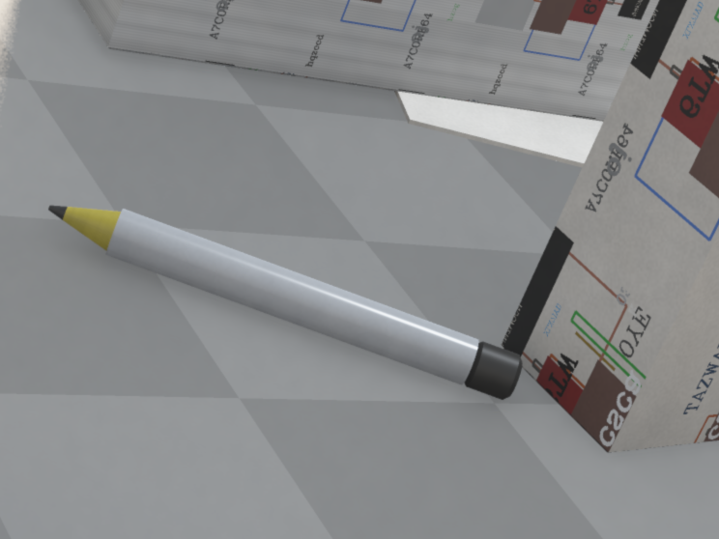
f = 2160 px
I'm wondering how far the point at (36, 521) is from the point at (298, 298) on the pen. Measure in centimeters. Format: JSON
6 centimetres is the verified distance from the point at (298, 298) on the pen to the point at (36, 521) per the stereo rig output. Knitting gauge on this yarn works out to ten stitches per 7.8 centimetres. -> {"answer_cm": 6}
